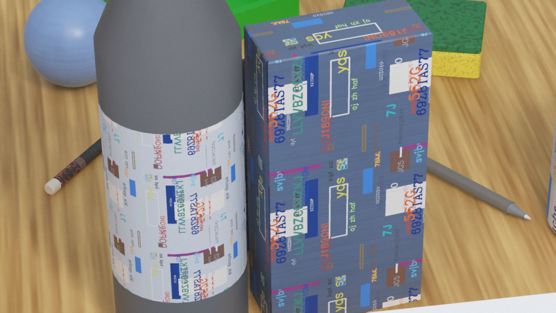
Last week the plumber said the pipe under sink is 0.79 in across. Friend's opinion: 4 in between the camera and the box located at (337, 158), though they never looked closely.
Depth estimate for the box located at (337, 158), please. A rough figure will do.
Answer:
about 37 in
